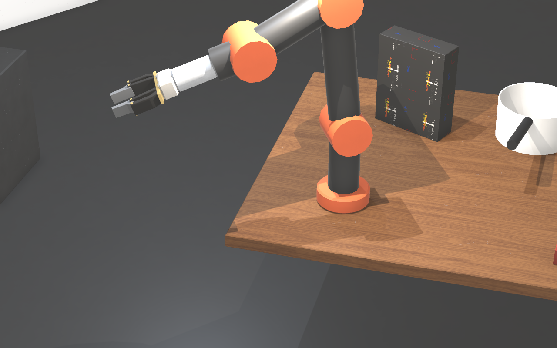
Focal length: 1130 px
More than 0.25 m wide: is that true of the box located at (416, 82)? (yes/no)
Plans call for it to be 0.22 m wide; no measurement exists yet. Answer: No.
